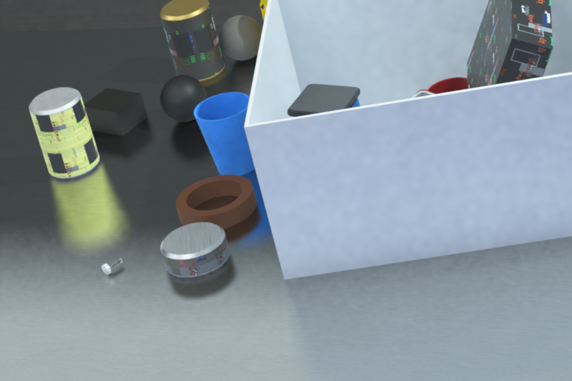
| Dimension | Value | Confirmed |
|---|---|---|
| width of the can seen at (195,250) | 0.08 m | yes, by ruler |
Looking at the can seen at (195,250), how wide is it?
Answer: 0.08 m
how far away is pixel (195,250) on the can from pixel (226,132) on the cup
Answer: 0.22 m
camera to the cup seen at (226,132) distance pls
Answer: 3.03 m
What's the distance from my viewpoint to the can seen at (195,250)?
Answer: 2.86 m
